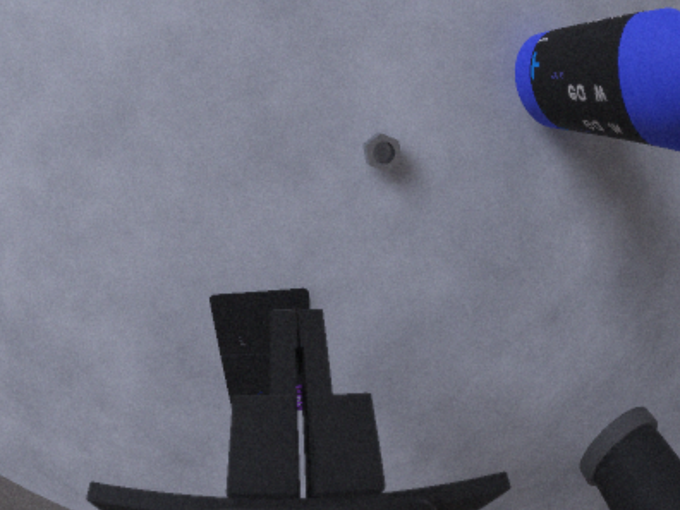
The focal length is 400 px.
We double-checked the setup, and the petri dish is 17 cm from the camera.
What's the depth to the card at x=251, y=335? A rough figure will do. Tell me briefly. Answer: The z-distance from the camera to the card at x=251, y=335 is 21 cm.
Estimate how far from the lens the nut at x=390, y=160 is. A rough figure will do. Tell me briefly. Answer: Along the camera's viewing axis, the nut at x=390, y=160 is 18 cm out.
